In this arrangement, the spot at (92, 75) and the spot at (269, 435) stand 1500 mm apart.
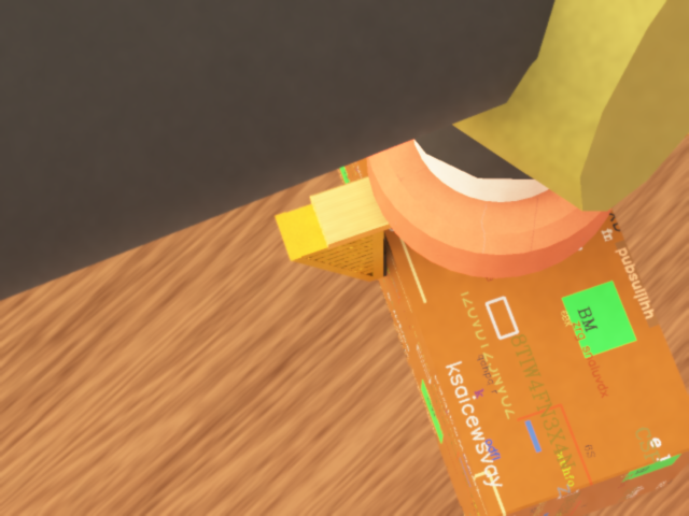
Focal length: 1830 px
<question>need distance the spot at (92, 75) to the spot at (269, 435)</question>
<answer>1500 mm</answer>
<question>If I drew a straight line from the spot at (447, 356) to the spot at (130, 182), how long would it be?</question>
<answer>approximately 299 mm</answer>
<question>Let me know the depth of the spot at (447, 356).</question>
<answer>approximately 562 mm</answer>
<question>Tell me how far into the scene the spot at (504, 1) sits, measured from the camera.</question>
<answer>approximately 338 mm</answer>
